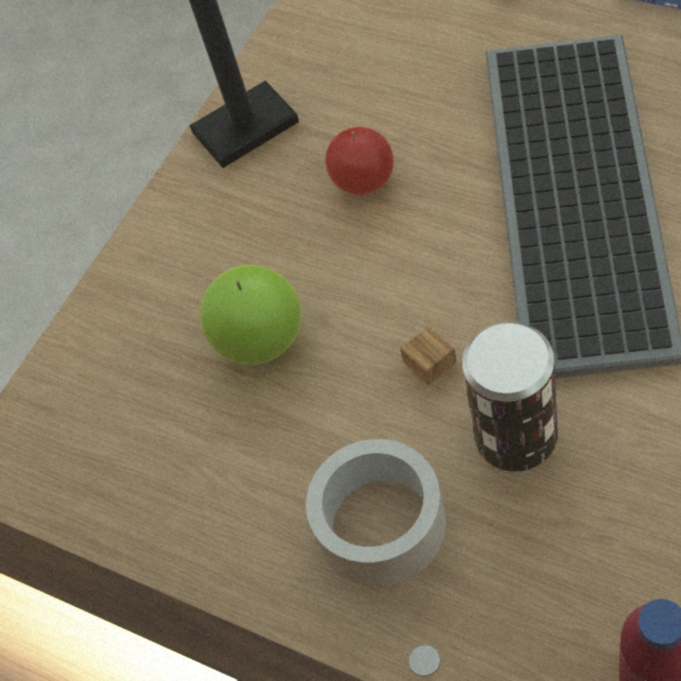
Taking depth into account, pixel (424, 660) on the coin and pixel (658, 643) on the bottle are 199 millimetres apart.
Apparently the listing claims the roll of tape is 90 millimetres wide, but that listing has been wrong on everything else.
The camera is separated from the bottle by 843 millimetres.
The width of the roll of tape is 98 millimetres.
